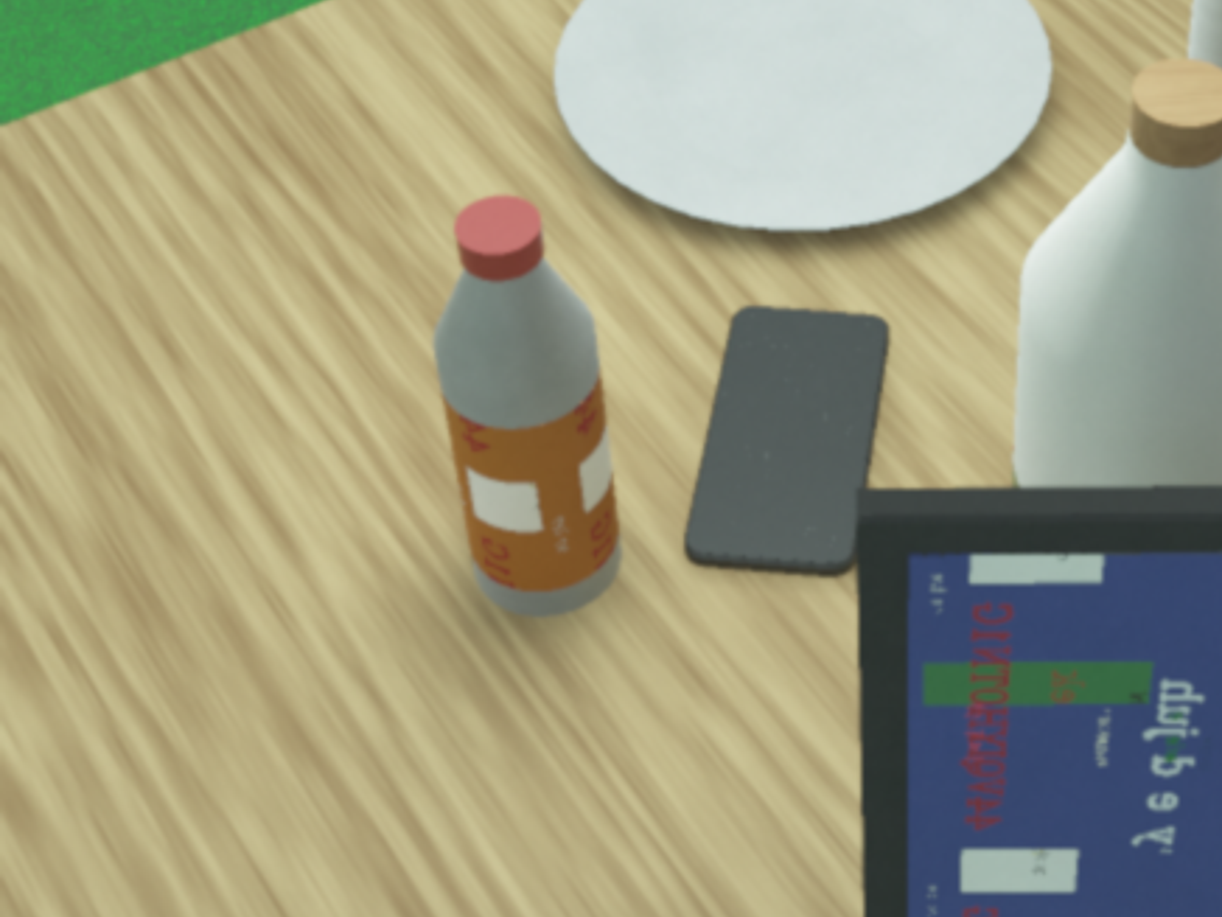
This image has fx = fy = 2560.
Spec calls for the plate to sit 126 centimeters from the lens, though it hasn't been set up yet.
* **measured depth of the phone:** 104 centimeters
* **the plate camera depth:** 121 centimeters
